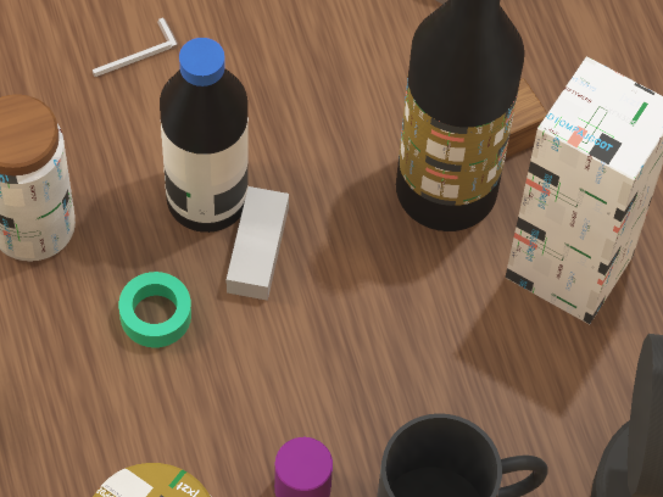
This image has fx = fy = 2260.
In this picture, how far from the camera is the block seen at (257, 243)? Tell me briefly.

Depth: 5.3 feet.

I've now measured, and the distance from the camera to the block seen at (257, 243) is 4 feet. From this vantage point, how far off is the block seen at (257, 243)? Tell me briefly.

No need to estimate: it's 4 feet.

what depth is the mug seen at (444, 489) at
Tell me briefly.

3.8 feet.

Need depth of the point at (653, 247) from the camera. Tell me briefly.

4.1 feet from the camera.

